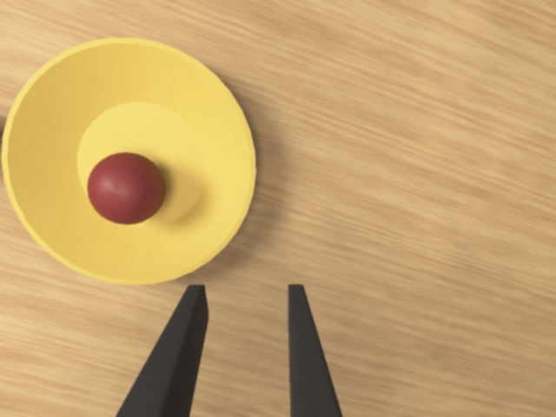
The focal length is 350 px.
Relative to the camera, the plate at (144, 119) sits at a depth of 22.5 cm.
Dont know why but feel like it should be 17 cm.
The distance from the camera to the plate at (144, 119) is 22.5 cm.
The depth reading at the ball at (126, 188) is 18.8 cm.
